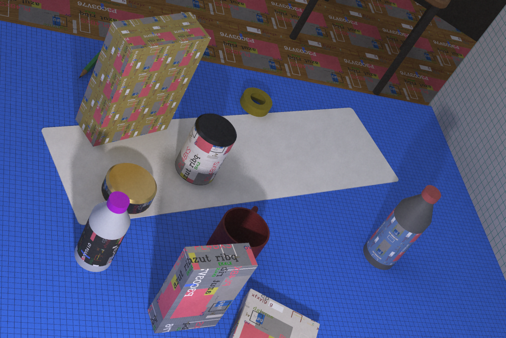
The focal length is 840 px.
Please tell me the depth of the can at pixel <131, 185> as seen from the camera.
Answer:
1339 mm
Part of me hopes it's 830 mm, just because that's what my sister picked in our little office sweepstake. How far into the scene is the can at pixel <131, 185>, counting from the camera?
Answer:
1339 mm
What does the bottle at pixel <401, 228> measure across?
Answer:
61 mm
